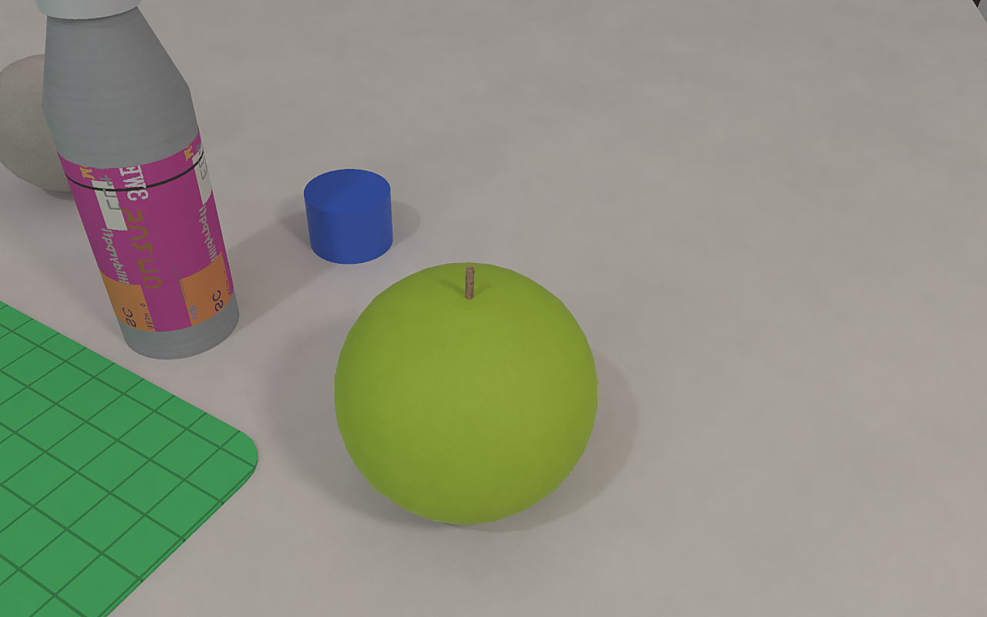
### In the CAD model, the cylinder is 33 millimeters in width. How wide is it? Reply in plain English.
I'll go with the given 33 millimeters.

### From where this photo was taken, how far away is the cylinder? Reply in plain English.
That's 298 millimeters.

